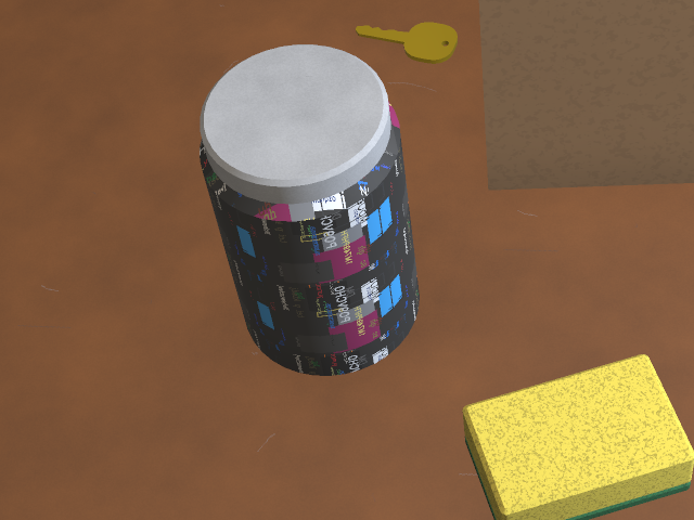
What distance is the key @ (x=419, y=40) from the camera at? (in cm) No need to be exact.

83 centimeters

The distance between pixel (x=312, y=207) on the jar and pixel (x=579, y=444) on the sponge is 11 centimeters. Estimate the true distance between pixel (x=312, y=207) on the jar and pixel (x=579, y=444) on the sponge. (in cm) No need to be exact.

11 centimeters

